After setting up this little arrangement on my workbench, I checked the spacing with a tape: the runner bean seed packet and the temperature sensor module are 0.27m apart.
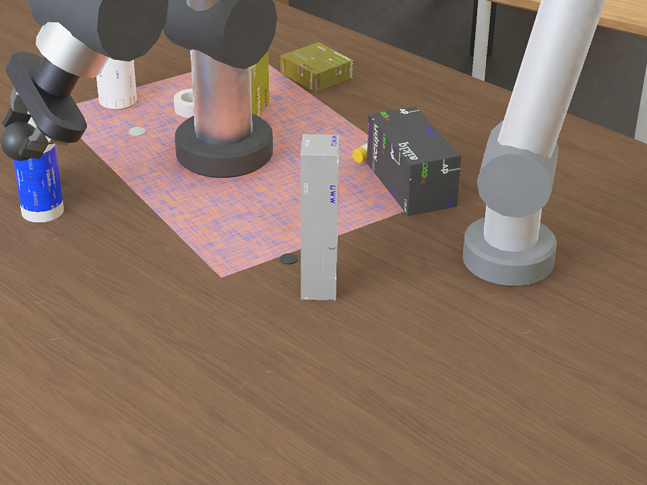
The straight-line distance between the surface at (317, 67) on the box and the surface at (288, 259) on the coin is 0.44m.
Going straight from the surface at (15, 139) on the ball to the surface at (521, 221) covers 0.56m.
